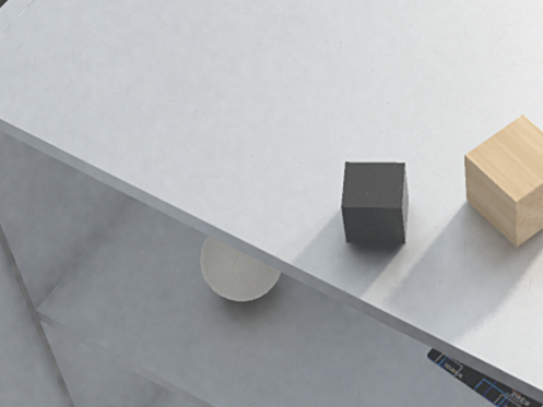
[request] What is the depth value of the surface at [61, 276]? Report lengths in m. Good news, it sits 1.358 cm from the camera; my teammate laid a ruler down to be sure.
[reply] That 1.358 cm doesn't fit this picture. I'd estimate 1.358 m.
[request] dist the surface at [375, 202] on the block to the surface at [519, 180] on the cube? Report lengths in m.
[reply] 0.079 m
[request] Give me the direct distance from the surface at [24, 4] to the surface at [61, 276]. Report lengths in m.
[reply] 0.247 m
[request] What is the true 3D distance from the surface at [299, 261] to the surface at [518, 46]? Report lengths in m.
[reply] 0.195 m
